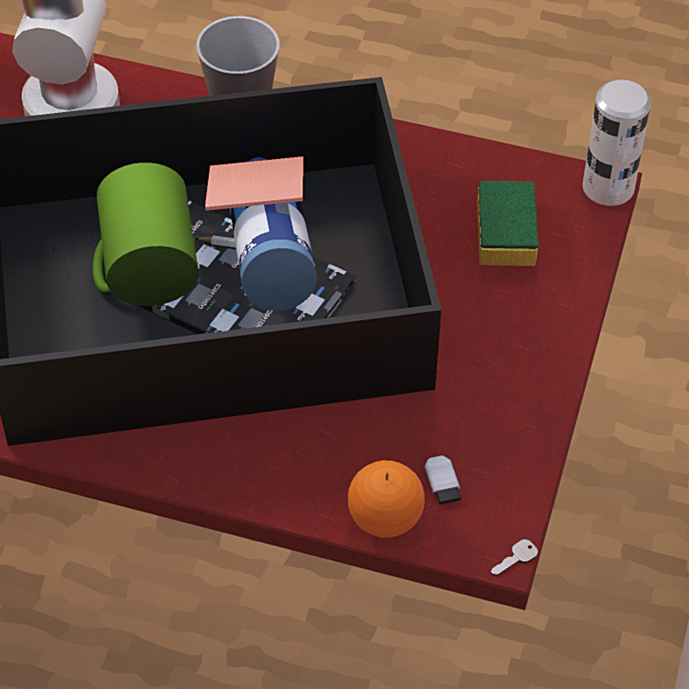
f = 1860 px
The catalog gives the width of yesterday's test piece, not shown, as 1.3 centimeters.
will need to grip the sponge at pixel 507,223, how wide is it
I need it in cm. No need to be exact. 6
